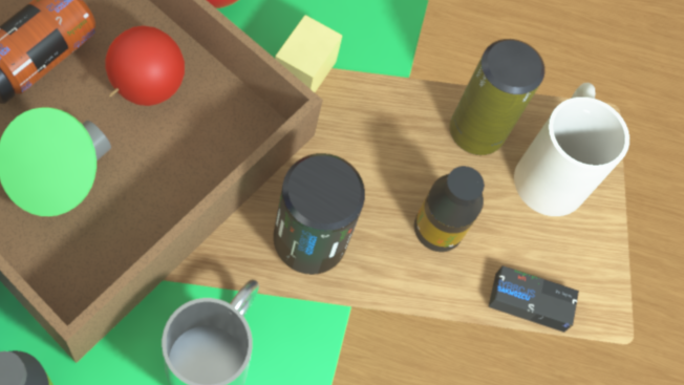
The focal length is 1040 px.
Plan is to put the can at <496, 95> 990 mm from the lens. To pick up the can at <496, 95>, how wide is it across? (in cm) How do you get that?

Distance from the camera ≈ 88.2 cm
Opposite edges: (470, 81), (522, 113)
Apparent size = √((522 − 470)² + (113 − 81)²) = 61 px
True size = distance from the camera × apparent size / focal length = 88.2 × 61 / 1040 = 5.2 cm
